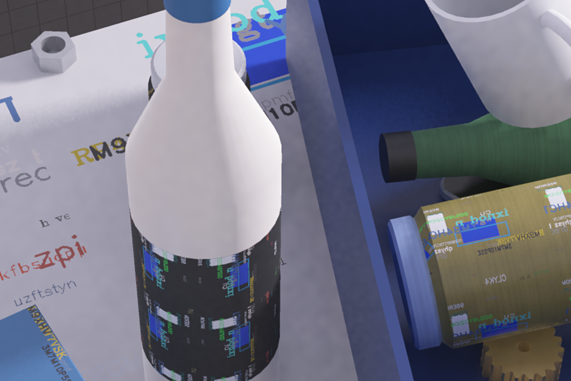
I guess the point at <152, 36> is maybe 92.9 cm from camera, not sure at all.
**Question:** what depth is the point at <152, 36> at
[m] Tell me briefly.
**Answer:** Around 1.155 m.

